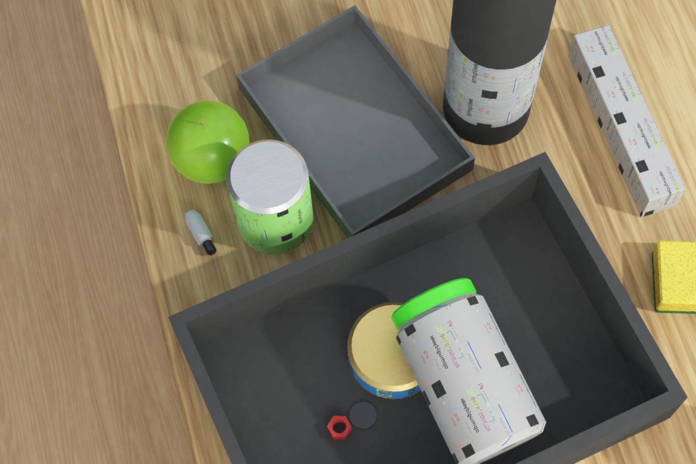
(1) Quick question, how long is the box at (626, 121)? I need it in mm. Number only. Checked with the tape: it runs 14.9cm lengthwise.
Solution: 149
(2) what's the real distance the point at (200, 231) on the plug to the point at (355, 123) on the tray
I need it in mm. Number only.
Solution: 148
